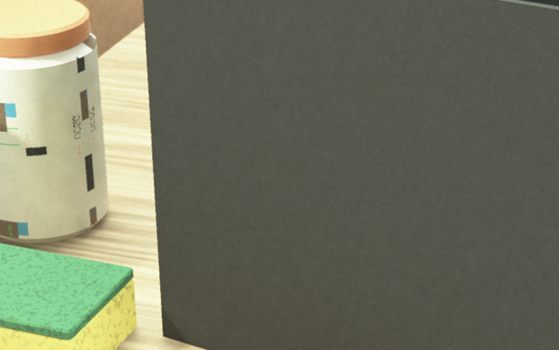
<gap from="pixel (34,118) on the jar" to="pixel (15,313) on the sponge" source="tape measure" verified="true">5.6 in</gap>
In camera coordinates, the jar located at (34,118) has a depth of 30.3 in.
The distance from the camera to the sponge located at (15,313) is 26.3 in.
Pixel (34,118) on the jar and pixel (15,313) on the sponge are 5.6 in apart.
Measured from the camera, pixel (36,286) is 27.3 in away.
